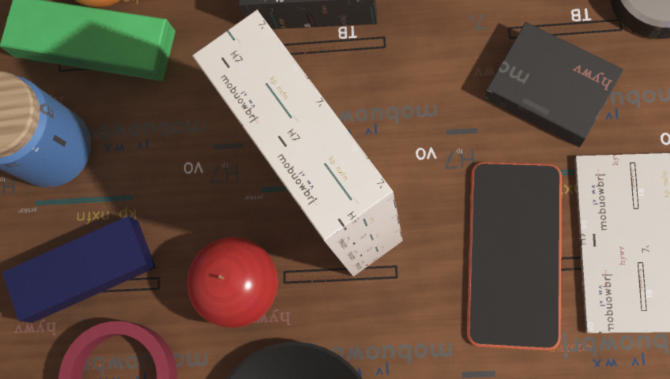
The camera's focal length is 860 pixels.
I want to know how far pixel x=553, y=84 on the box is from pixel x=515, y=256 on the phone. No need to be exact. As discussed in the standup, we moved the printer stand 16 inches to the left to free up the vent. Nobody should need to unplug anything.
About 6 inches apart.

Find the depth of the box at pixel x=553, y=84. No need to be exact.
29 inches, roughly.

